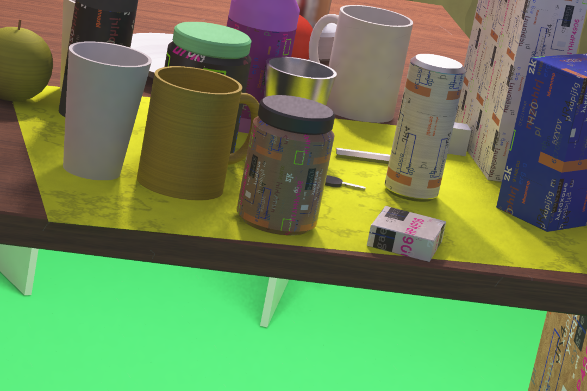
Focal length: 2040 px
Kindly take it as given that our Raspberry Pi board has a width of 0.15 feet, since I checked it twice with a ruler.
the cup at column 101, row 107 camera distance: 5.9 feet
